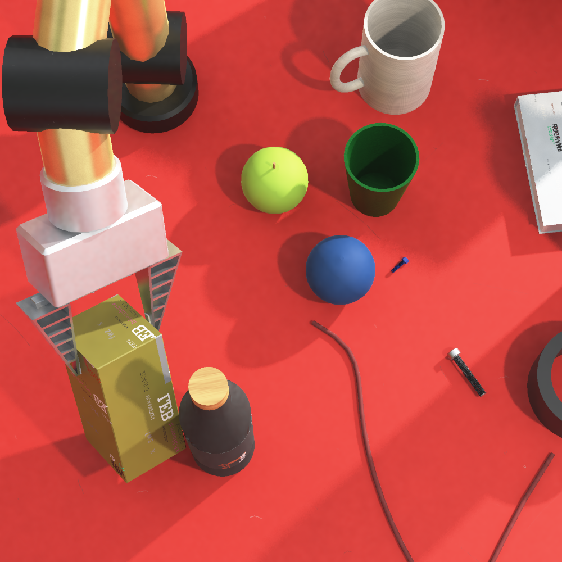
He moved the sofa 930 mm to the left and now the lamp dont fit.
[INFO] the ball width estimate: 65 mm
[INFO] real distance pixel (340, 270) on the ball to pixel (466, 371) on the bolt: 156 mm
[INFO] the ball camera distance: 1125 mm
